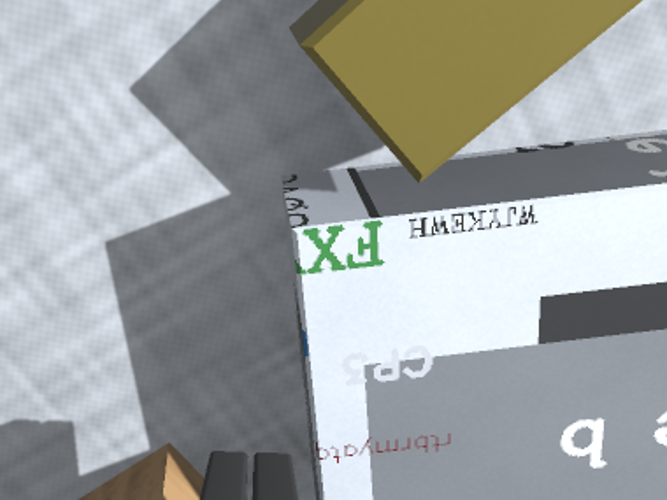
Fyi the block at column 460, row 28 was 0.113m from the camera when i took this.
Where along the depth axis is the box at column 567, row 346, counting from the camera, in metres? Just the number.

0.135

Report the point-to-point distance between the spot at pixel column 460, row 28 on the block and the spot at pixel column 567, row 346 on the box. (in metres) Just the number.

0.06

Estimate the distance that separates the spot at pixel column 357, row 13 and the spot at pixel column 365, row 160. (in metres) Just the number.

0.04

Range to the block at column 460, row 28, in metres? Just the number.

0.113

